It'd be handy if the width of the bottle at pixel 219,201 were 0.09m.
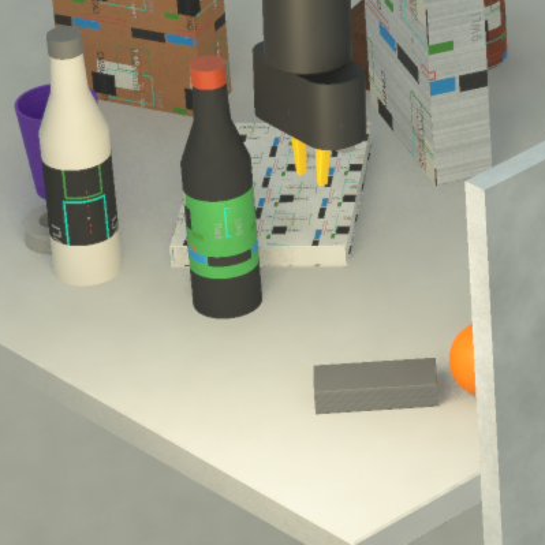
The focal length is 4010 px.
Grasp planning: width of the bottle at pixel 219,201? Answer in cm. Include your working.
Distance from the camera ~ 338.4 cm
Opposite edges: (184, 189), (252, 184)
Apparent size = sqrt((252 - 184)**2 + (189 - 184)**2) = 68 px
Physical size = distance from the camera * apparent size / focal length = 338.4 * 68 / 4010 = 5.7 cm
